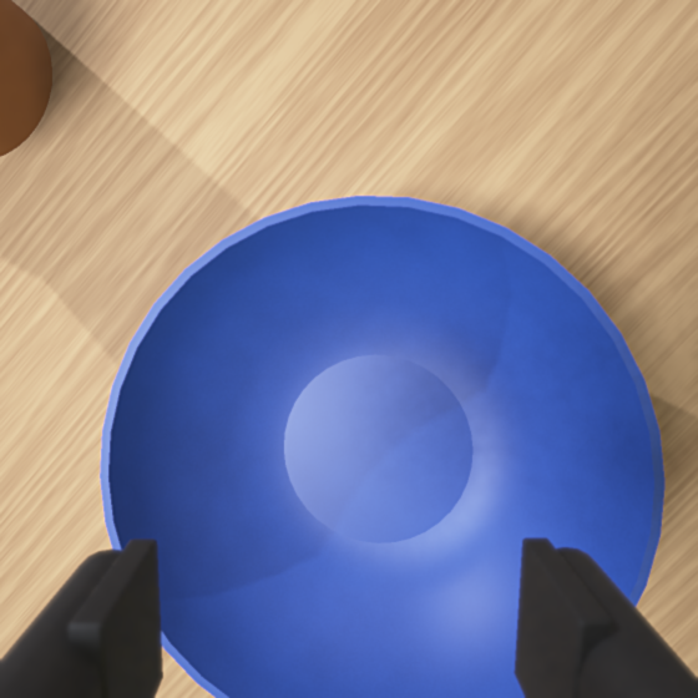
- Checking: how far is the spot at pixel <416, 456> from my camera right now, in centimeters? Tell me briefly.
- 23 cm, roughly.
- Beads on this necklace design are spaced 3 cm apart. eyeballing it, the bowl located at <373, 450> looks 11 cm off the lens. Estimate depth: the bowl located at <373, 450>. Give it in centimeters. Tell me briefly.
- Roughly 23 cm.
